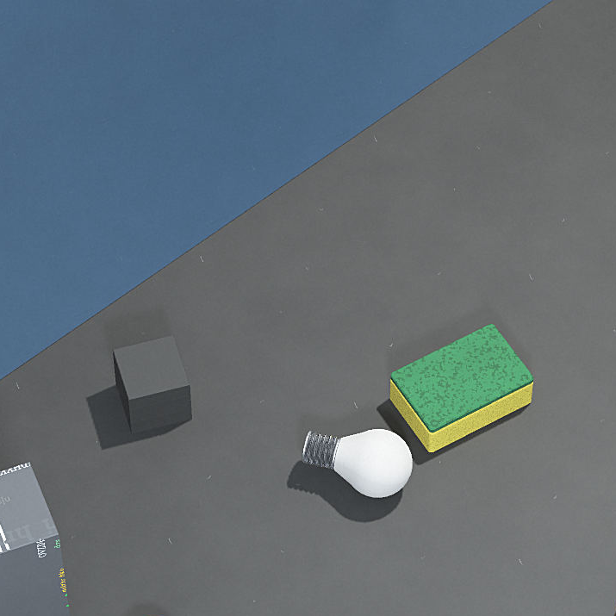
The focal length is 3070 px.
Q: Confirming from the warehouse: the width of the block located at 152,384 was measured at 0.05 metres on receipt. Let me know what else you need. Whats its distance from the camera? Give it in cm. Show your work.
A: Actual size ~ 5.0 cm (your figure)
Edge pixels: (118, 392), (186, 375)
Size in pixels = sqrt((186 - 118)**2 + (392 - 375)**2) = 70 px
Depth = focal length * actual size / size in pixels = 3070 * 5.0 / 70 = 219.3 cm
